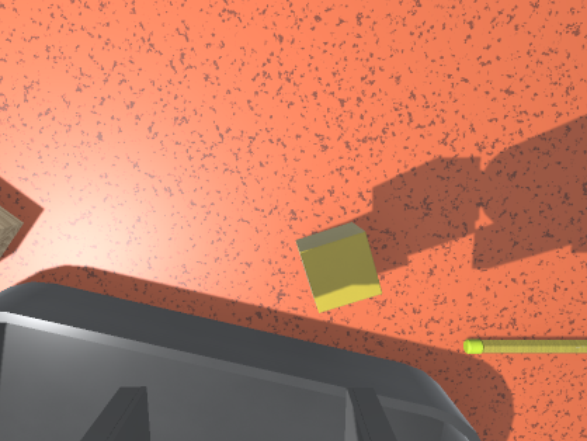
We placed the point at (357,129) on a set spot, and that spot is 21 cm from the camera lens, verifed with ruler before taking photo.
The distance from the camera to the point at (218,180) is 21 cm.
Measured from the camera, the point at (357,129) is 21 cm away.
